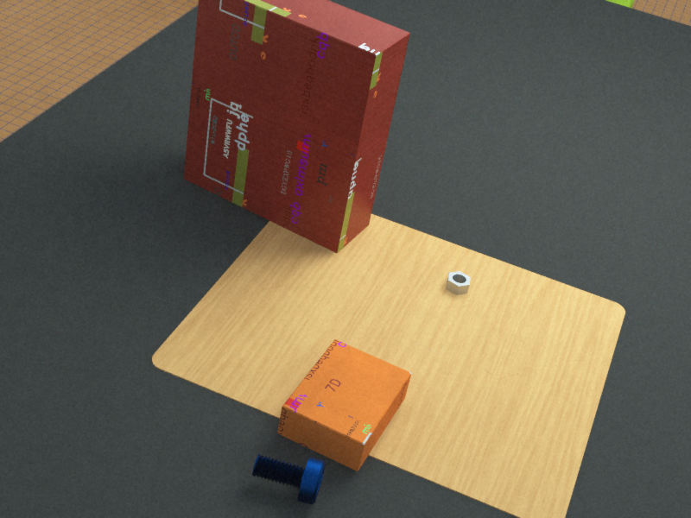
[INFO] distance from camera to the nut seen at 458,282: 0.934 m
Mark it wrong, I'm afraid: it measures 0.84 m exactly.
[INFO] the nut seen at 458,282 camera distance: 0.84 m
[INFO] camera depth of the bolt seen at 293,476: 0.646 m
